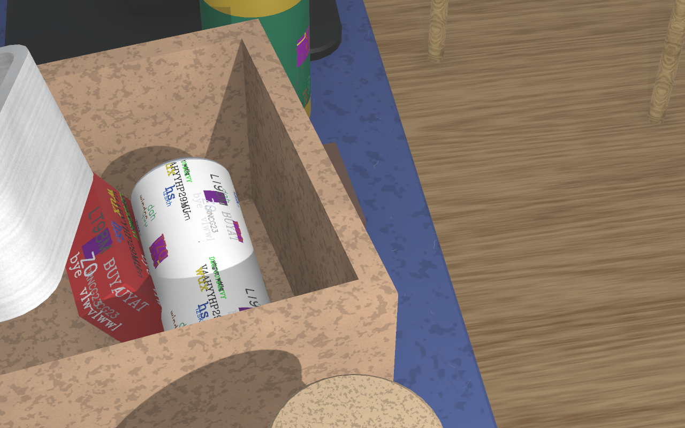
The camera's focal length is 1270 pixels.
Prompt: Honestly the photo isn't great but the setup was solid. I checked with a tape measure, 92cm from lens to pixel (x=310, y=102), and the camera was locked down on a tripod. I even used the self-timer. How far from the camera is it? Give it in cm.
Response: 92 cm

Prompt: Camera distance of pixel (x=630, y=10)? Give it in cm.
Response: 262.1 cm

